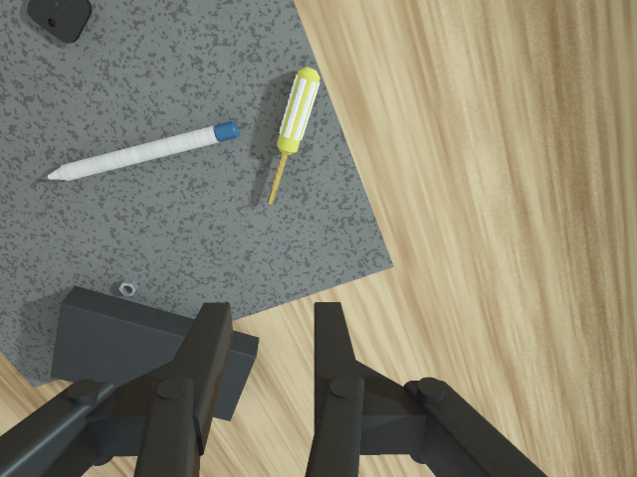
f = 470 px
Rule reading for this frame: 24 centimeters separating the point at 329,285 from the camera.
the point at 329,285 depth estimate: 24 centimeters
